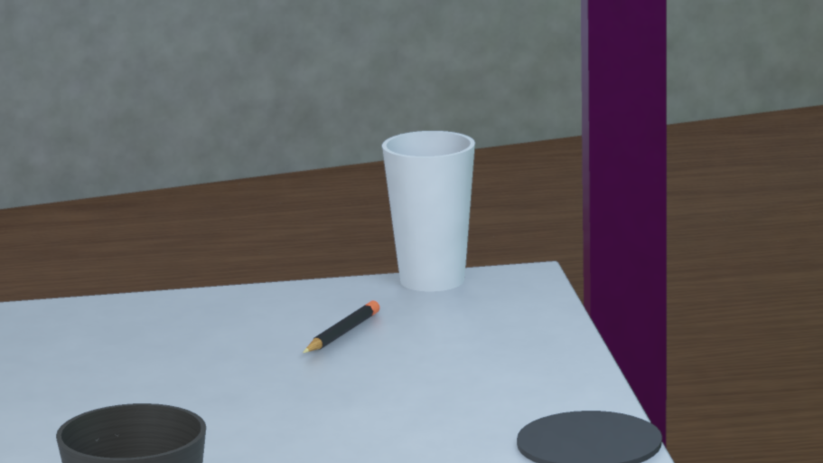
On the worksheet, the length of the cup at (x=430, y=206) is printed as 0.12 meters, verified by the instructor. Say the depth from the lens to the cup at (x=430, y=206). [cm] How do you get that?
True size ≈ 12.0 cm (given)
Opposite edges: (428, 131), (428, 290)
Apparent size = 290 - 131 = 159 px
Focal length ≈ 2990 px
Depth = focal length × true size / apparent size = 2990 × 12.0 / 159 = 225.7 cm
